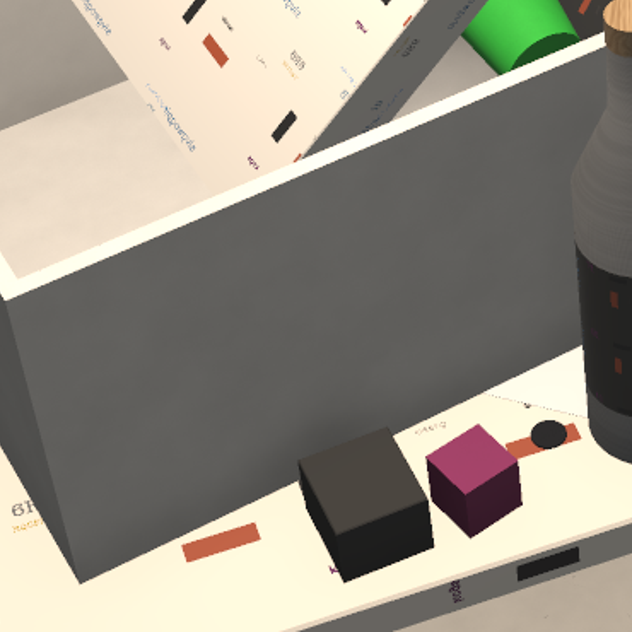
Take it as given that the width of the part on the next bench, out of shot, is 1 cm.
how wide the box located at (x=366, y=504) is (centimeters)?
6

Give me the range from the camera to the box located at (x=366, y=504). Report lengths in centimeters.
141

